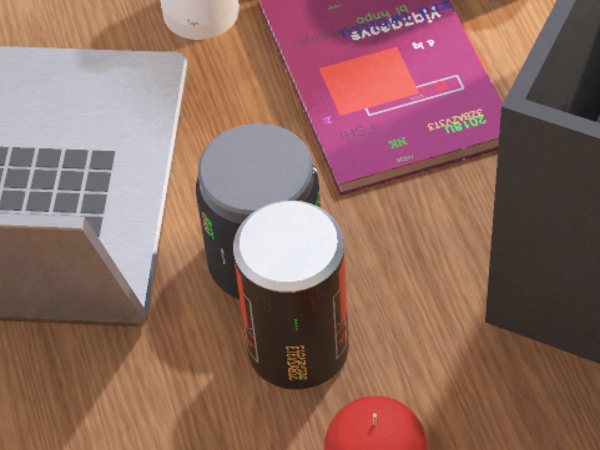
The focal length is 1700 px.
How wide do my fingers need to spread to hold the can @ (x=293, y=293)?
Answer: 64 mm
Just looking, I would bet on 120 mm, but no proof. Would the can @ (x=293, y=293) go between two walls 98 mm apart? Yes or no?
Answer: yes
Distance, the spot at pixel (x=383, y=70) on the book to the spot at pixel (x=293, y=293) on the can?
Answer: 284 mm
